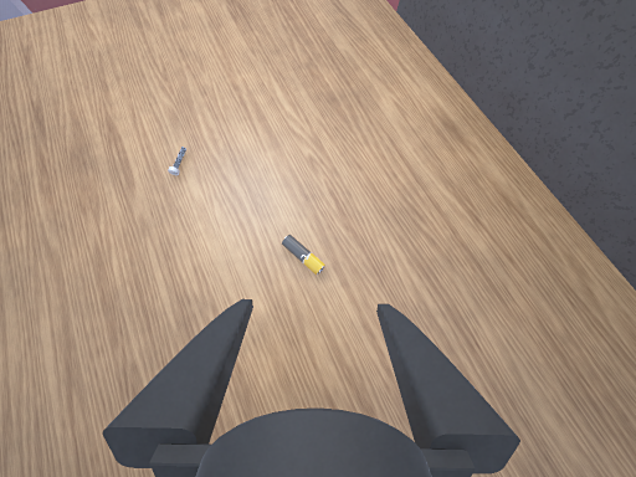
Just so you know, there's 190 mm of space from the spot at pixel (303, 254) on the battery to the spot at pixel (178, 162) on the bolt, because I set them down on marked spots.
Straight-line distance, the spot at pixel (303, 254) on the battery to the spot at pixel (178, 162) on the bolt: 190 mm.
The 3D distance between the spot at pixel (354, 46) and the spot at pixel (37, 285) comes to 497 mm.
